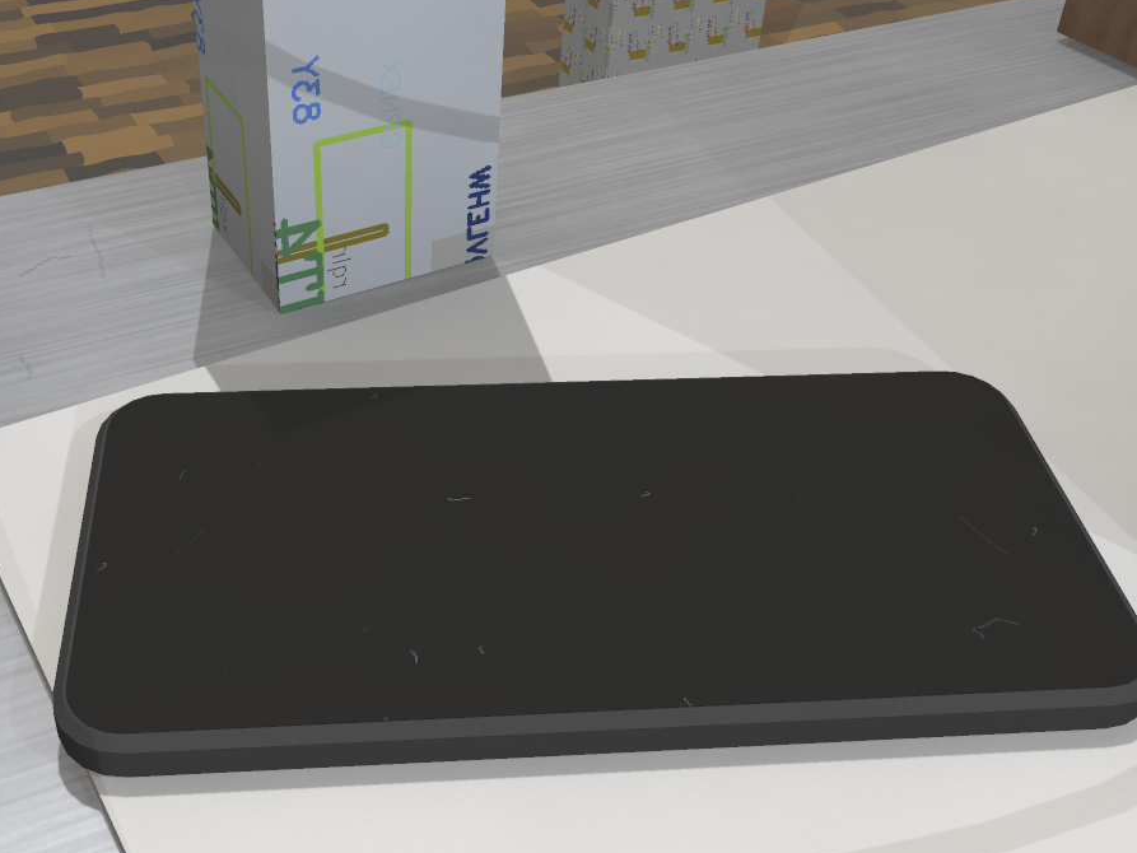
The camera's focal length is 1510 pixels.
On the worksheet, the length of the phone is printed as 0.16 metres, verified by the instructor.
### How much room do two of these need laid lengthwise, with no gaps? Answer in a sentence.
It works out to 0.32 metres.

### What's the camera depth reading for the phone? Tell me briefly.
Depth: 0.231 metres.

